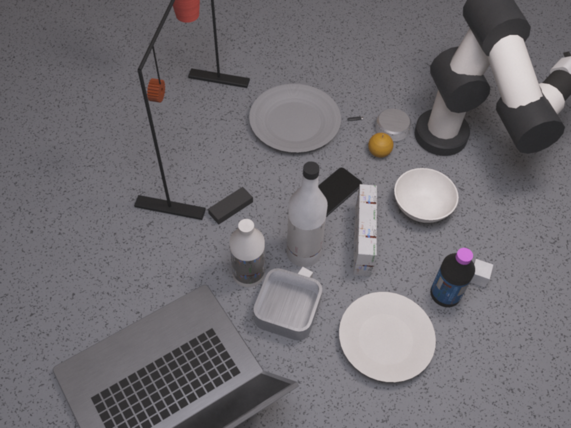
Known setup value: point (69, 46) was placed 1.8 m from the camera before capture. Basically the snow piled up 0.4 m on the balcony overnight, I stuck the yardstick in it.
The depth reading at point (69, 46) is 1.8 m.
